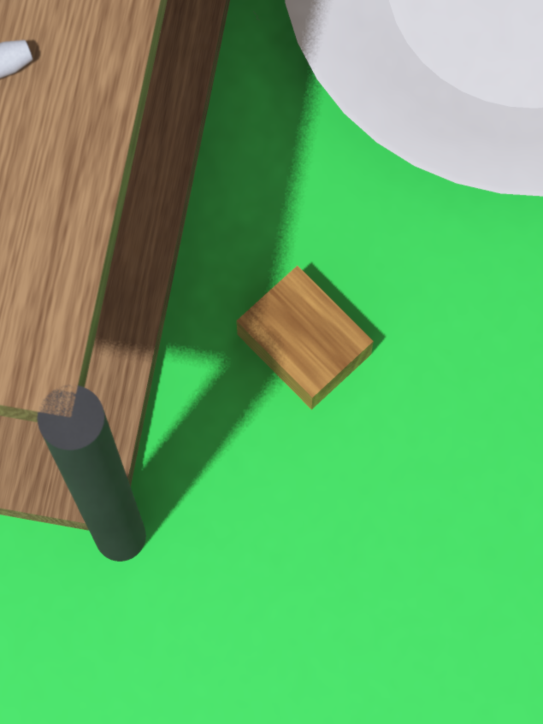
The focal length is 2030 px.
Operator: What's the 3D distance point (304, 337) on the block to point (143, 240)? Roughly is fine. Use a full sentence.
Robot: Between point (304, 337) on the block and point (143, 240), the distance is 0.08 meters.
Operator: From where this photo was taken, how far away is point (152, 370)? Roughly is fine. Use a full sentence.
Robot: In camera coordinates, point (152, 370) has a depth of 0.87 meters.
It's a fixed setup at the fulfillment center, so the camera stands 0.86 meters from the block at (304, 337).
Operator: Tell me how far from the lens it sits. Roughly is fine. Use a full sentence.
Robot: The z-distance from the camera to the block at (304, 337) is 0.86 meters.
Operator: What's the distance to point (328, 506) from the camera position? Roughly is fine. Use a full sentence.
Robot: The camera is separated from point (328, 506) by 0.86 meters.
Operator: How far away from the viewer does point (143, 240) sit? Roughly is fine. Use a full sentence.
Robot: In camera coordinates, point (143, 240) has a depth of 0.88 meters.
